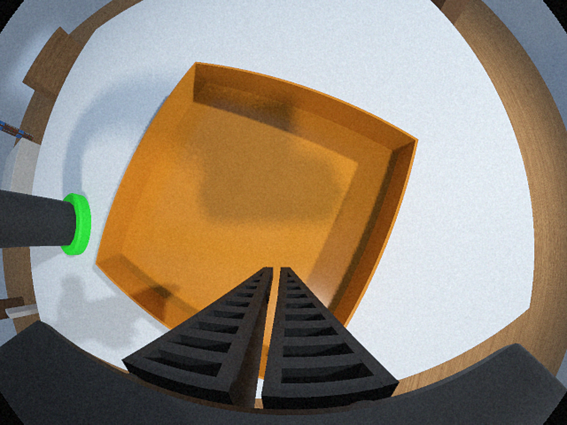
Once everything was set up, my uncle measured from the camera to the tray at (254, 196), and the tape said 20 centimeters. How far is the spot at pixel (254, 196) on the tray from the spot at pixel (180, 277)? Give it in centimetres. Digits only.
11.7

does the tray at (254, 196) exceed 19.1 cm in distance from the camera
Yep.

